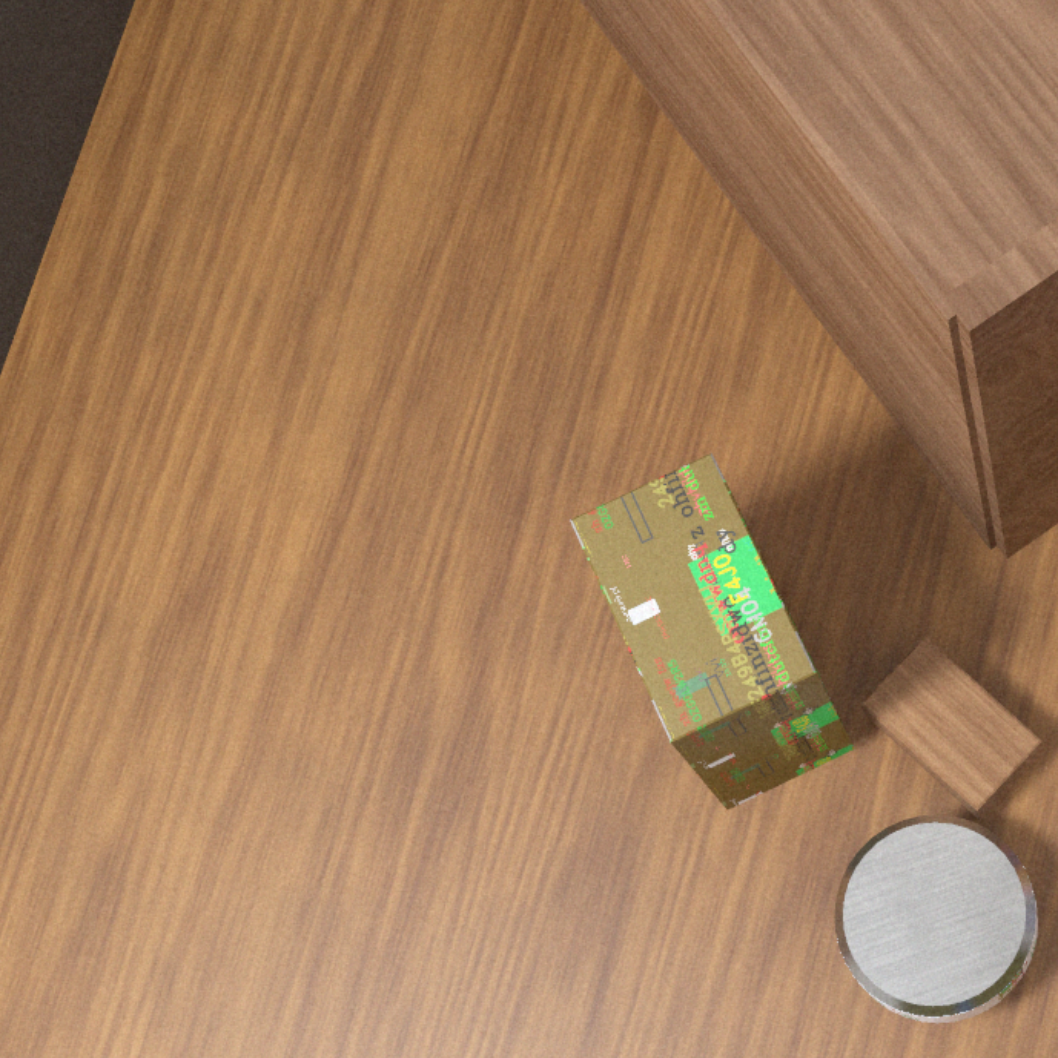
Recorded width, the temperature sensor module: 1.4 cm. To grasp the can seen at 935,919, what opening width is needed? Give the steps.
Depth ≈ 111.2 cm
Endpoints: (864, 846), (1010, 991)
Size in pixels = √((1010 − 864)² + (991 − 846)²) = 206 px
Focal length ≈ 2650 px
Real size = depth × size in pixels / focal length = 111.2 × 206 / 2650 = 8.6 cm
